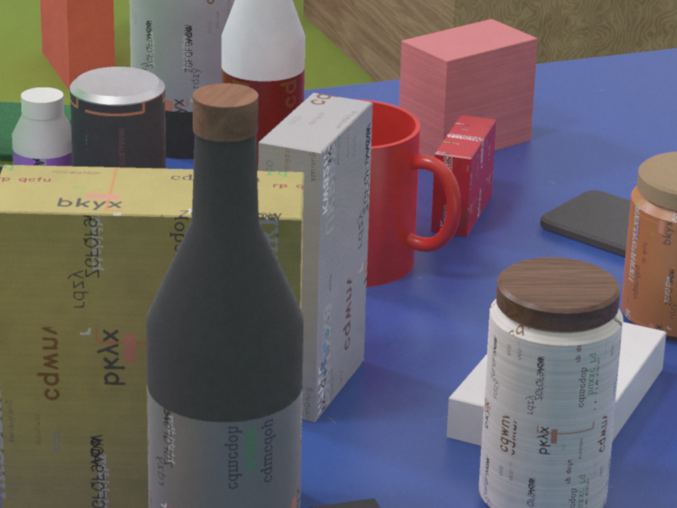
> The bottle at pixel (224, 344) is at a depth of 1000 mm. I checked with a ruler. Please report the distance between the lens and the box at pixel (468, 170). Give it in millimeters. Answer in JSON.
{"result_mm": 1544}
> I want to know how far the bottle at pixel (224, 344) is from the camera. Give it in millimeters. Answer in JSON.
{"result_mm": 1000}
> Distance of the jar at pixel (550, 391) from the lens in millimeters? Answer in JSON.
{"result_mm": 1171}
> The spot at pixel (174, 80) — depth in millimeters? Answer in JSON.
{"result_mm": 1657}
